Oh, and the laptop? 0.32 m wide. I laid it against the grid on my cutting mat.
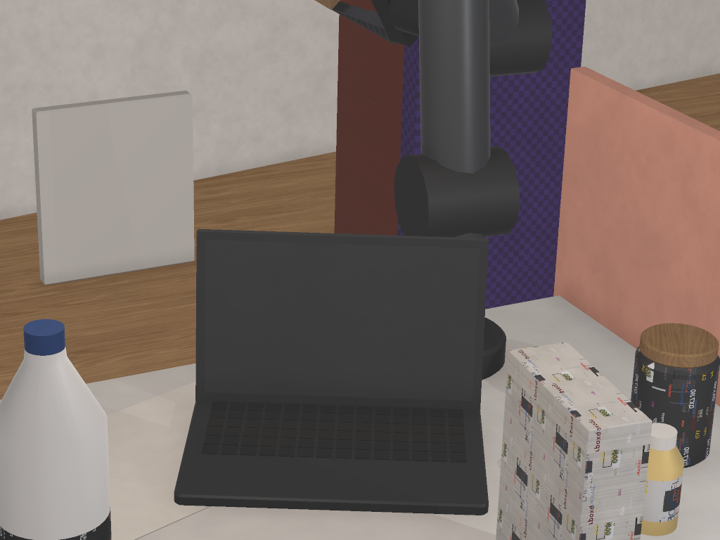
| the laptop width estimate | 0.32 m |
